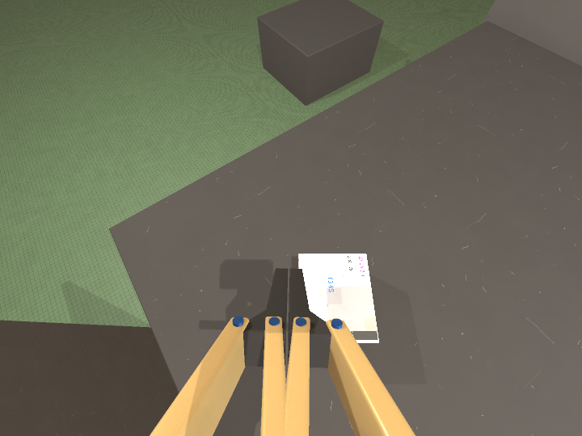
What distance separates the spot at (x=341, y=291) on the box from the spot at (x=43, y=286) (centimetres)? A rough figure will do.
approx. 137 cm
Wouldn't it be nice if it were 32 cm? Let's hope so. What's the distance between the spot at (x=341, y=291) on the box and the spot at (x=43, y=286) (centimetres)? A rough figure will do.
approx. 137 cm
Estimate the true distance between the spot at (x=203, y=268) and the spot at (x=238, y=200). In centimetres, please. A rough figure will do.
approx. 14 cm
